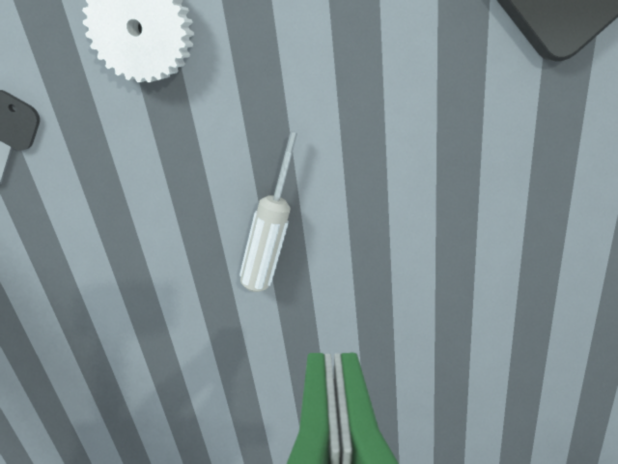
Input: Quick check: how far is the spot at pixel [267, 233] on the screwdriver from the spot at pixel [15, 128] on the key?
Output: 13.9 centimetres
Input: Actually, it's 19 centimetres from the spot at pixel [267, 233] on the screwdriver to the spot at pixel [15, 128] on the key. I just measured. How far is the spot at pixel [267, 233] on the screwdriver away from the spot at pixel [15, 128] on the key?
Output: 19 centimetres
